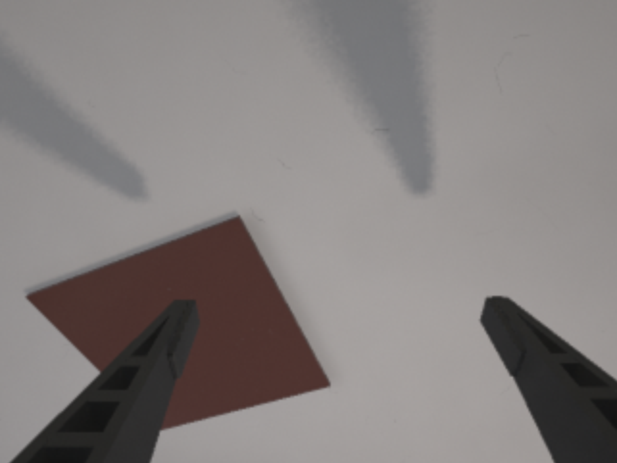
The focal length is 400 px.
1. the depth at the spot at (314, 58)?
11.5 cm, roughly.
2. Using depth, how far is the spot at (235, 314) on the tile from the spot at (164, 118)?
~7.5 cm
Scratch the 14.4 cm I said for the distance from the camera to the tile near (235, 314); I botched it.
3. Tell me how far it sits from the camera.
I'd say 15.5 cm.
